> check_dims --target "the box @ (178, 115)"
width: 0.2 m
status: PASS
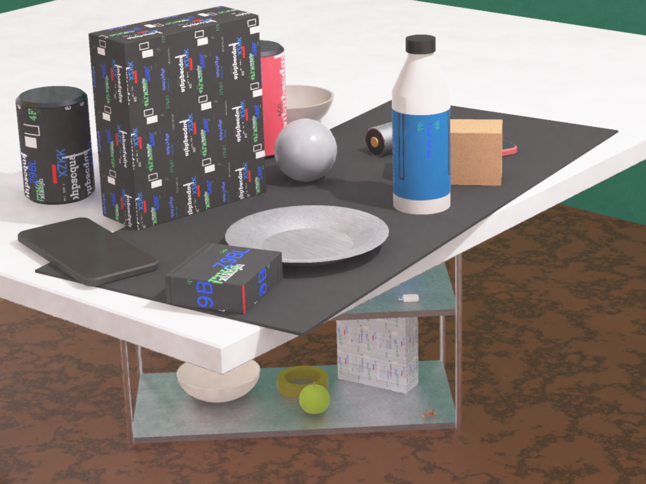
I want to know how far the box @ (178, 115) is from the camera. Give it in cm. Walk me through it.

True span: about 20.0 cm (from the question)
Edges: (95, 124), (262, 111)
Span in pixels = sqrt((262 - 95)^2 + (124 - 111)^2) = 168 px
Focal length: about 1650 px
Distance = focal length * true span / span in pixels = 1650 * 20.0 / 168 = 196.4 cm
